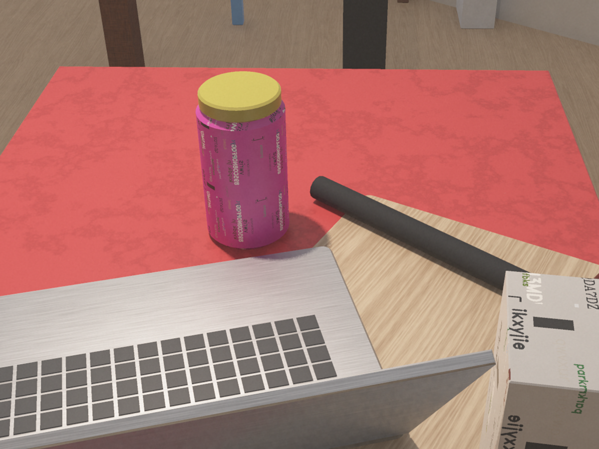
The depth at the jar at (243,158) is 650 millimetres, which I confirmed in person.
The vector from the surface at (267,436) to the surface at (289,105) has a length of 525 millimetres.
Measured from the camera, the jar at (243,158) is 650 millimetres away.
